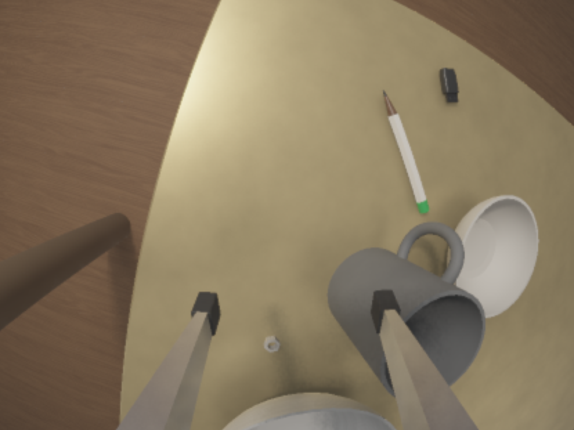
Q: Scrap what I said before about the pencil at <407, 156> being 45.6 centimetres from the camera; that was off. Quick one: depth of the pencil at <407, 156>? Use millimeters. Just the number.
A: 266
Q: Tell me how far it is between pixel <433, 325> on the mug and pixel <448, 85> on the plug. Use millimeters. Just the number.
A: 219
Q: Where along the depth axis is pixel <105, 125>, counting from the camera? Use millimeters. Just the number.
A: 885
